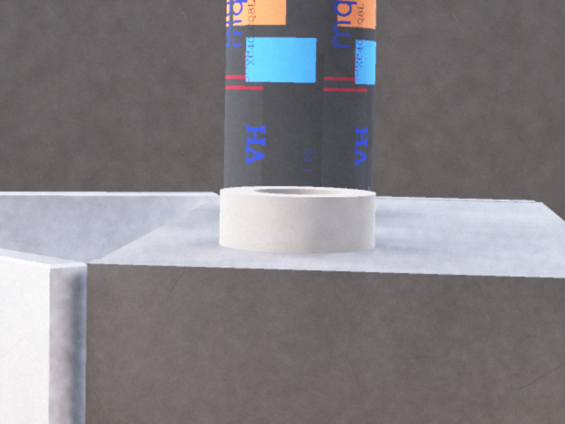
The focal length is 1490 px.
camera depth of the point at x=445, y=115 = 362.7 cm
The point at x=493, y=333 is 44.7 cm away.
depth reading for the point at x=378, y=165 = 365.2 cm
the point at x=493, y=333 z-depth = 44.7 cm
